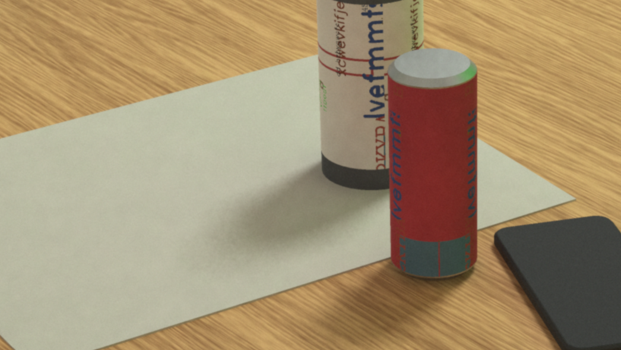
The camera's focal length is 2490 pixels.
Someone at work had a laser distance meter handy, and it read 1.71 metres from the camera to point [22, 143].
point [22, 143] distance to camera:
1.71 metres.
